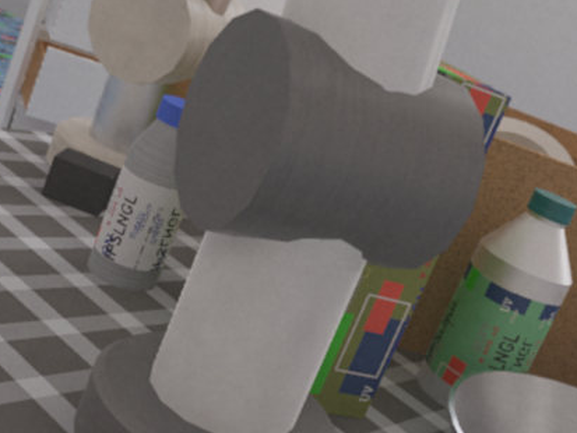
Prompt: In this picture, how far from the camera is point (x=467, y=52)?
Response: 3921 millimeters

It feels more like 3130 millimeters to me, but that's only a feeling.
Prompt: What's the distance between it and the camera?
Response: 3921 millimeters

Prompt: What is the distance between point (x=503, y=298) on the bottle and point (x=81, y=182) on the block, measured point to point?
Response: 316 millimeters

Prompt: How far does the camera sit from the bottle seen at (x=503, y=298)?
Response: 598 millimeters

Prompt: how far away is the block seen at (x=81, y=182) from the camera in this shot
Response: 693 millimeters

